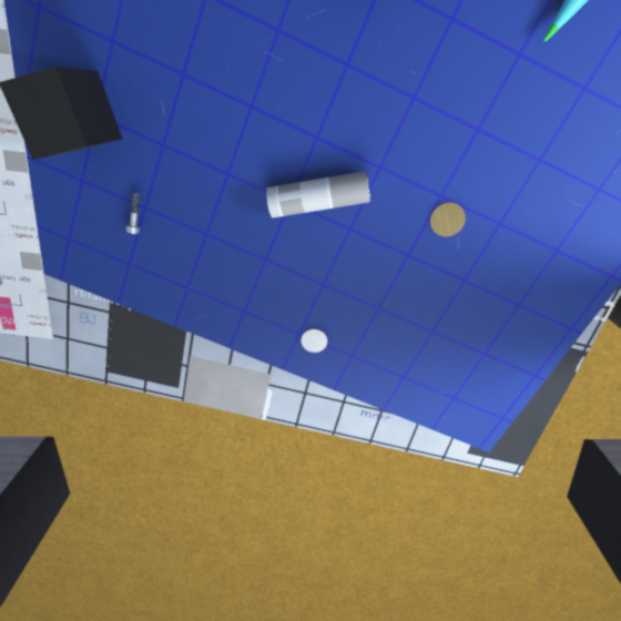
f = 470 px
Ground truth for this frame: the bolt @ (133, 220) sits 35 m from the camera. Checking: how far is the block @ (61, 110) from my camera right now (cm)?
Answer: 27.7 cm.
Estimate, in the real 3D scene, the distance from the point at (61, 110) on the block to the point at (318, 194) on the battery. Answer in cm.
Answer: 16.3 cm.
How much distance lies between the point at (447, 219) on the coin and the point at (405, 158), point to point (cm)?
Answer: 5.4 cm.
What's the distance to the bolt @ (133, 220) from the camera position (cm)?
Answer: It looks closer to 34.9 cm, so I'd double-check that 35 m.
